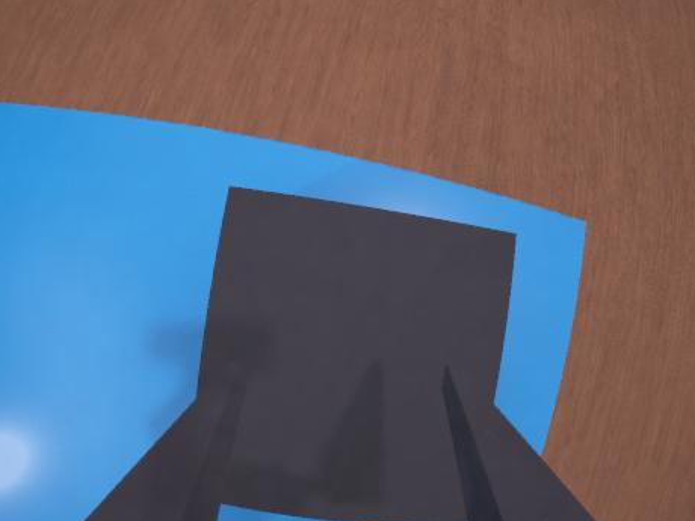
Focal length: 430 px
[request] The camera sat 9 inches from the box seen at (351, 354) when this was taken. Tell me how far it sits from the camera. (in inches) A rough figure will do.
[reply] 9 inches.
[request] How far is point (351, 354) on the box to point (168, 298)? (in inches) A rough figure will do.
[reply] 6 inches.
